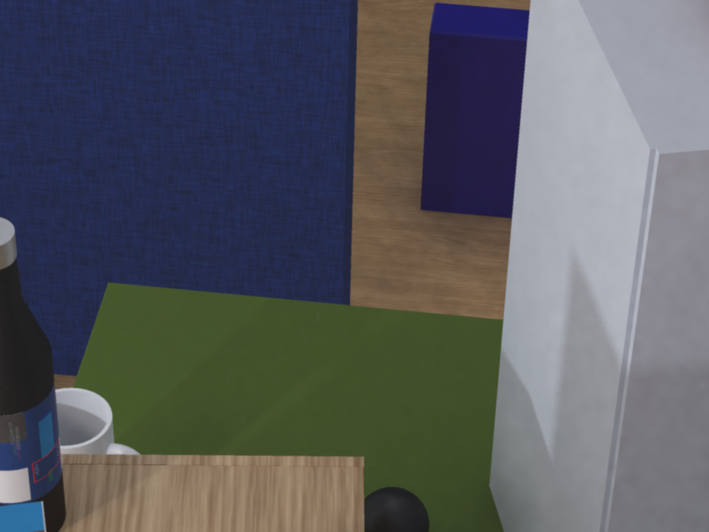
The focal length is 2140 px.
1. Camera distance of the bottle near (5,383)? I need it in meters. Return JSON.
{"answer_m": 1.27}
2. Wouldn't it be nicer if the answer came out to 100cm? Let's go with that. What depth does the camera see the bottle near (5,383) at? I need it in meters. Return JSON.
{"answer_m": 1.27}
